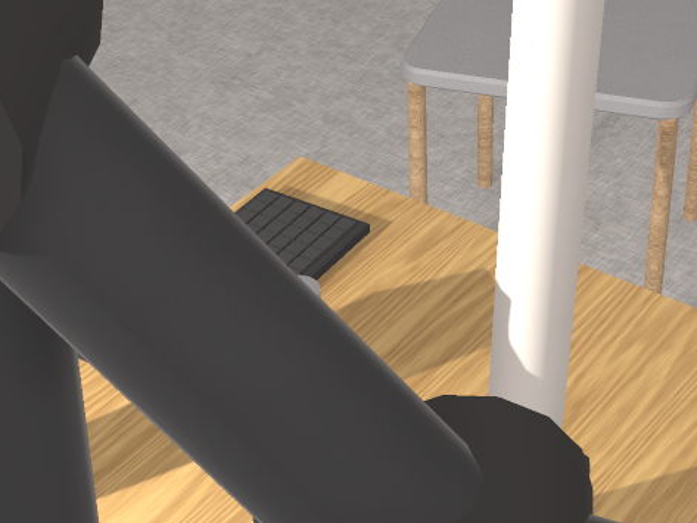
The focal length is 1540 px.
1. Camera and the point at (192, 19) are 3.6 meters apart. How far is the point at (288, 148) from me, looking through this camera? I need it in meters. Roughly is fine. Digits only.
3.13
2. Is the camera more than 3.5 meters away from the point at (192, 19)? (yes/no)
Yes
